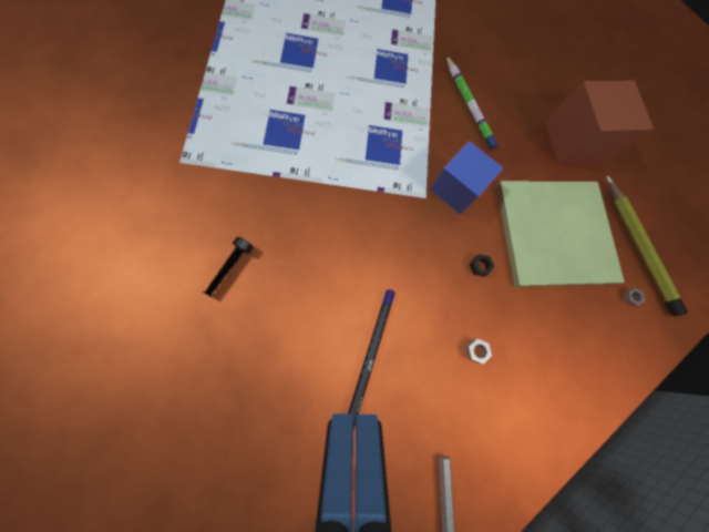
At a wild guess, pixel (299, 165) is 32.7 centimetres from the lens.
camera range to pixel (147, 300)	24.1 centimetres.
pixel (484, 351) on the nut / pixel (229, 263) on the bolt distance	20.5 centimetres.
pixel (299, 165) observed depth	28.2 centimetres.
